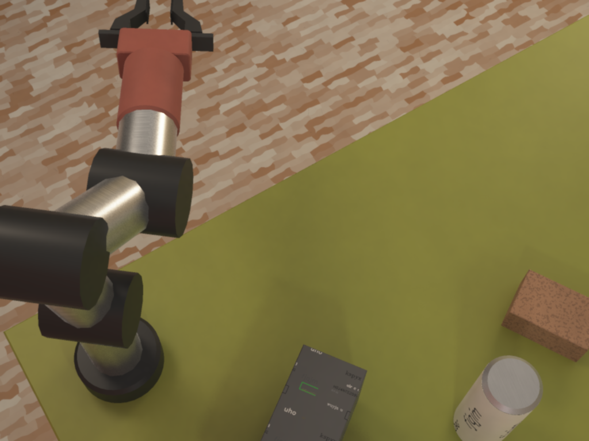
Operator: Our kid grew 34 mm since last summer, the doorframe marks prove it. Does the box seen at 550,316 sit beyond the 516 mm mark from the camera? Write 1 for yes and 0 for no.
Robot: 1
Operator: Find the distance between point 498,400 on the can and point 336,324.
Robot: 221 mm
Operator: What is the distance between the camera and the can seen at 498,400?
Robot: 668 mm
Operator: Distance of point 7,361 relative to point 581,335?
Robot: 1153 mm
